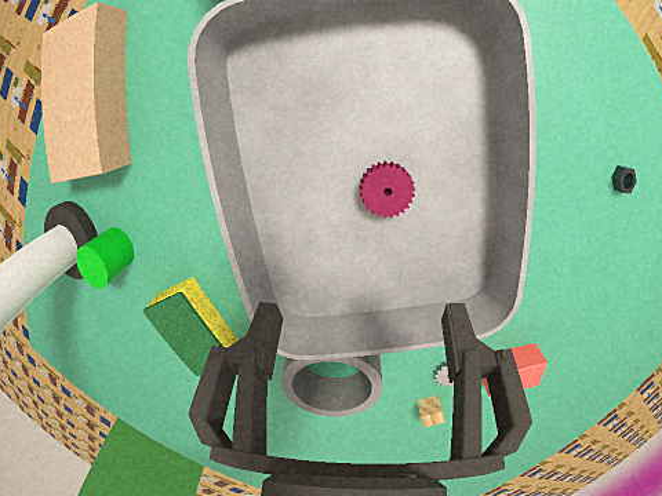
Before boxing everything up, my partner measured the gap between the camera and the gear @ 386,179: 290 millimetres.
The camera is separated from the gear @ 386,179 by 290 millimetres.
